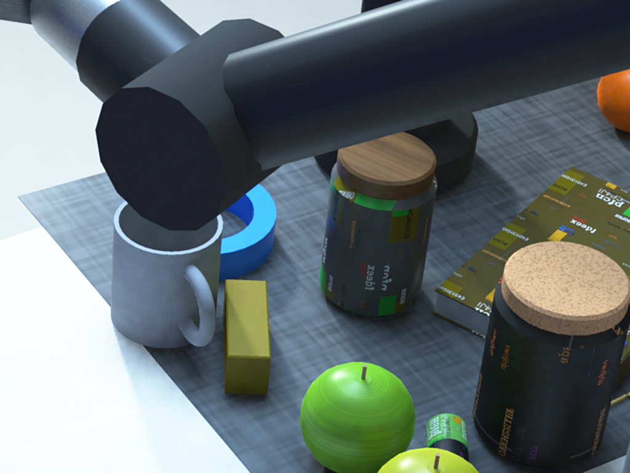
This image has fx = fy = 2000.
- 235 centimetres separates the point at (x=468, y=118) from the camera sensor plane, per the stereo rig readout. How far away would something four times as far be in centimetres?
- Going by the figure you gave, it's 940 centimetres.
